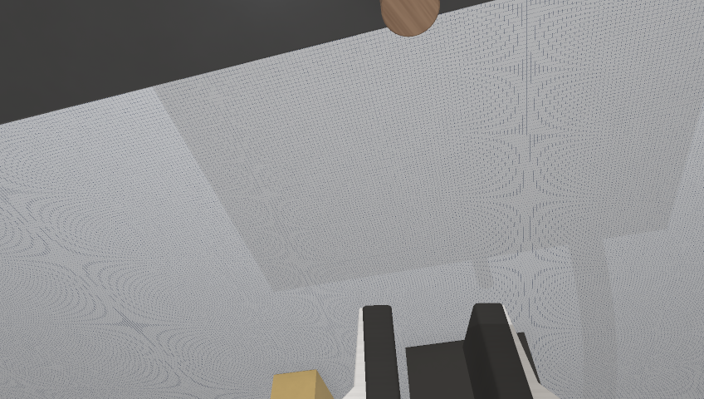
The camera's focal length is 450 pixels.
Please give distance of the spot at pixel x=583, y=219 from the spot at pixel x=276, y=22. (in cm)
Roughly 161.8 cm
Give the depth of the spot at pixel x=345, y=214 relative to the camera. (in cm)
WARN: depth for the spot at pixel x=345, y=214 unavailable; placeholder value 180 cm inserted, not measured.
Roughly 167.7 cm
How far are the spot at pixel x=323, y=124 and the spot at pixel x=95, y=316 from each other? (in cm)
Roughly 152.4 cm
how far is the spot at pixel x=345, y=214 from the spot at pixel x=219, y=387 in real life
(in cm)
Roughly 153.1 cm
